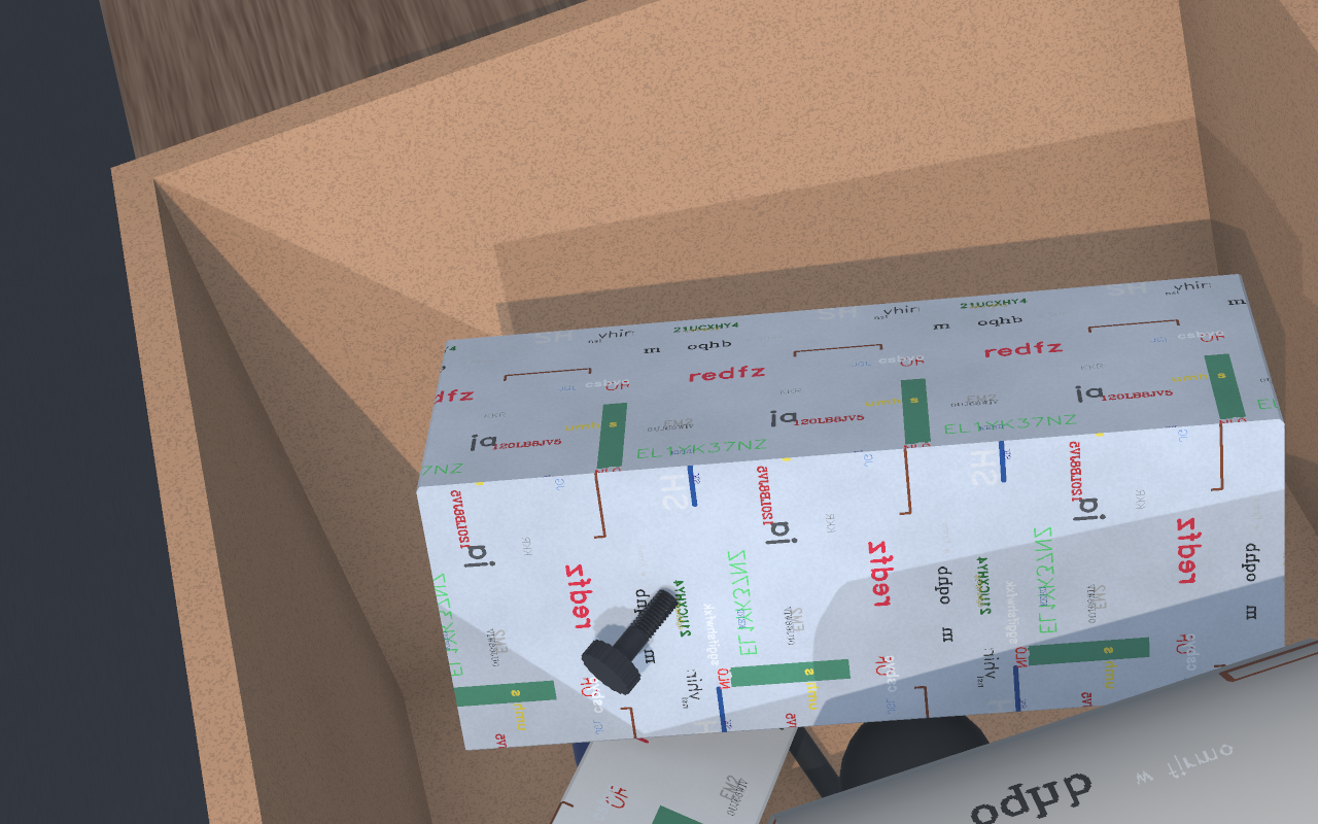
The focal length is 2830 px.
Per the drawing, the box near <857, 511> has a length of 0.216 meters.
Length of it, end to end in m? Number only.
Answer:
0.216
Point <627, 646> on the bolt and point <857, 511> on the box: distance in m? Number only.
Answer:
0.067
